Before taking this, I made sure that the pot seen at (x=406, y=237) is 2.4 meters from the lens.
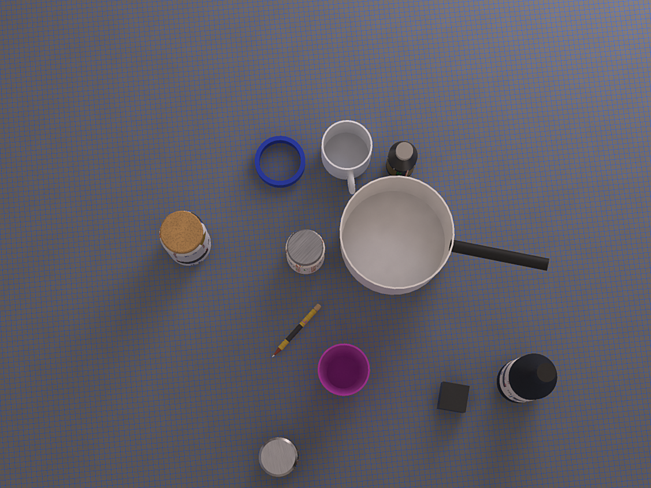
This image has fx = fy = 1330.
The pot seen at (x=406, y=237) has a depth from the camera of 2.4 meters.
